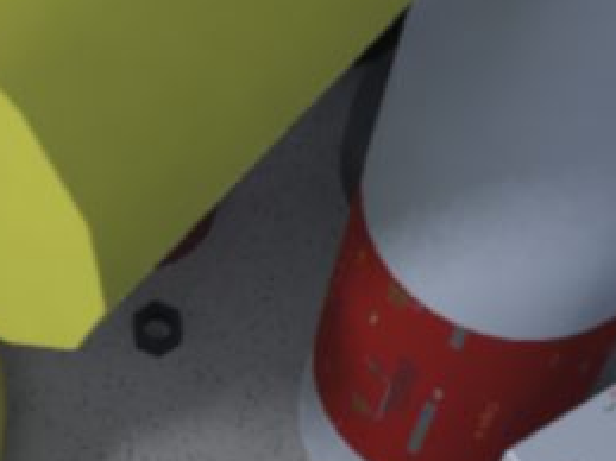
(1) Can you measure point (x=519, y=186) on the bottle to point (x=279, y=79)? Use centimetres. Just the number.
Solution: 22
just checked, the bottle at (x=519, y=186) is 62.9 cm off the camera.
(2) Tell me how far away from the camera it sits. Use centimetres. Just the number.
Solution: 62.9
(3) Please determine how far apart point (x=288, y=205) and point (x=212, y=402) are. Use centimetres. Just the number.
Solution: 8.2
